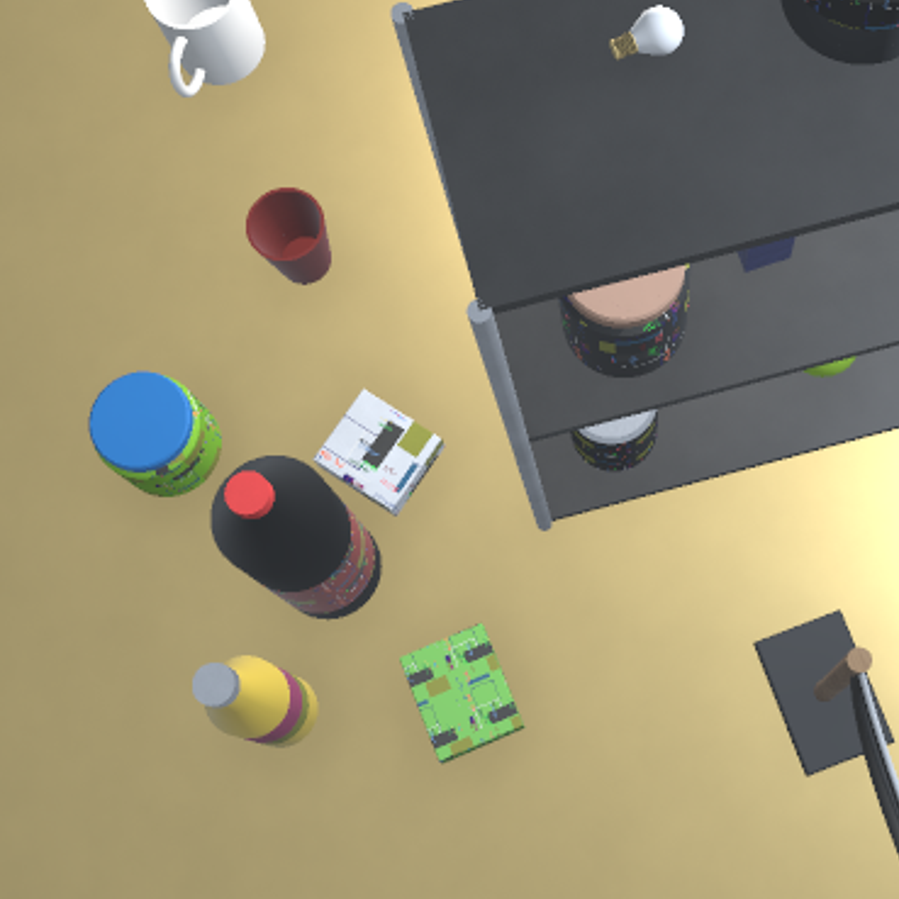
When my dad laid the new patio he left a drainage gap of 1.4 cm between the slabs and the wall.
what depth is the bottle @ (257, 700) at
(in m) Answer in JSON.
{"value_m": 1.24}

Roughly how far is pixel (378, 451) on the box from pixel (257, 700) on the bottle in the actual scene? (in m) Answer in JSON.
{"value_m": 0.27}

